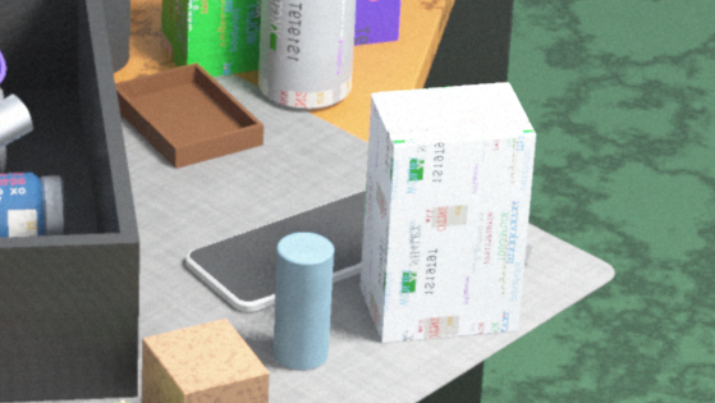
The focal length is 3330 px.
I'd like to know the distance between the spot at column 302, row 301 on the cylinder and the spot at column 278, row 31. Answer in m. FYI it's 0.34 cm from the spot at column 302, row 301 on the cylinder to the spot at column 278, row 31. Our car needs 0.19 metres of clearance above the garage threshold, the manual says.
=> About 0.34 metres, going by the photo. Is 0.34 cm a typo?
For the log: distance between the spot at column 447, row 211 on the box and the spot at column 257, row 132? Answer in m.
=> ~0.28 metres
